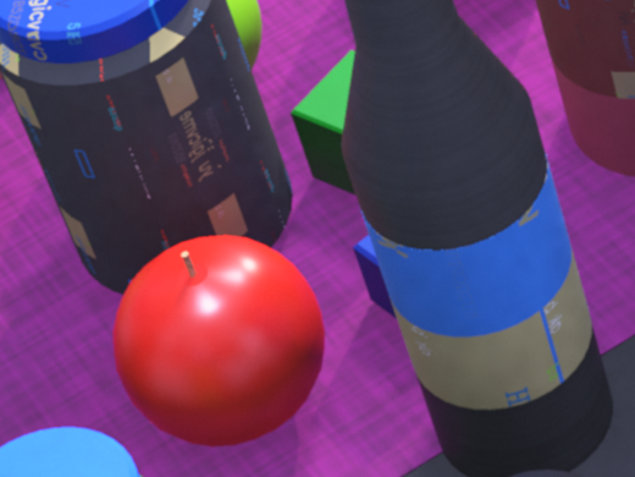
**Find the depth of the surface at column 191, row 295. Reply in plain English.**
106.1 centimetres or so.

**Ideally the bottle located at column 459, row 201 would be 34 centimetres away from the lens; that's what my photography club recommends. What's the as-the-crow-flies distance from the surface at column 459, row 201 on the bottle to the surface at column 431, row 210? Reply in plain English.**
Roughly 0.9 centimetres.

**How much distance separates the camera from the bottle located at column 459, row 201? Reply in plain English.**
It's roughly 96.3 centimetres from the lens.

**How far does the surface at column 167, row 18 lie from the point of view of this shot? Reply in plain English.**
It's roughly 107.3 centimetres from the lens.

